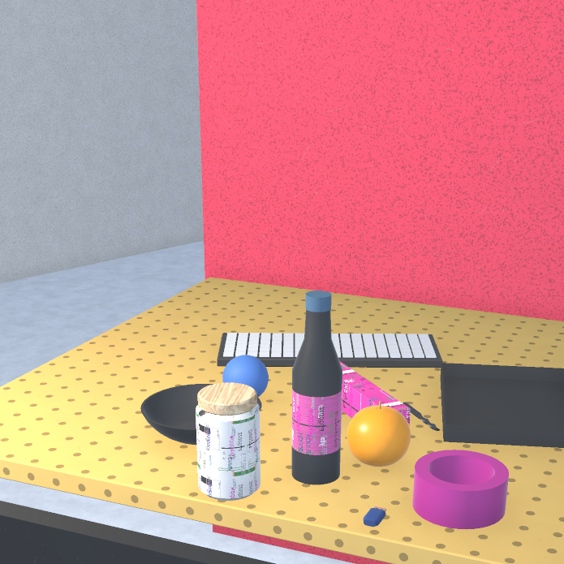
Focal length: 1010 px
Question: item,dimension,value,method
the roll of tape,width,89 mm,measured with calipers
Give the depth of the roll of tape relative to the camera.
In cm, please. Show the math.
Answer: Actual size = 8.9 cm (from the question)
Edge pixels: (414, 485), (507, 493)
Apparent size = sqrt((507 - 414)^2 + (493 - 485)^2) = 93 px
Depth = focal length * actual size / apparent size = 1010 * 8.9 / 93 = 96.7 cm
